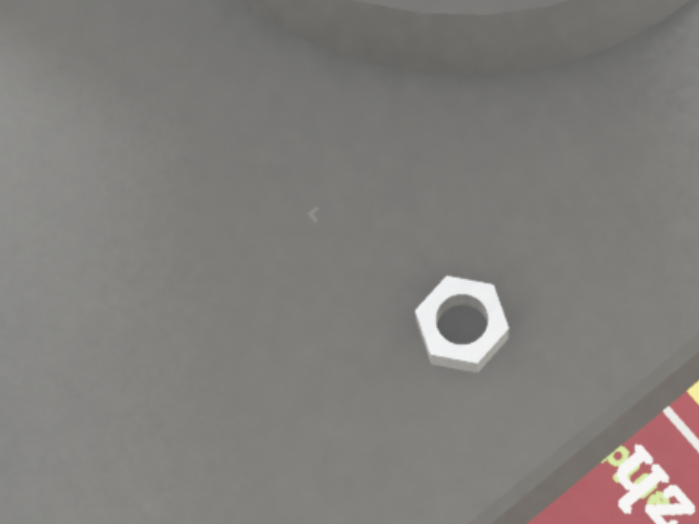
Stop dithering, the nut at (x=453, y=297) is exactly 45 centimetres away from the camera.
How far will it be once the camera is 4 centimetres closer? Going by the figure you gave, it's 41 centimetres.
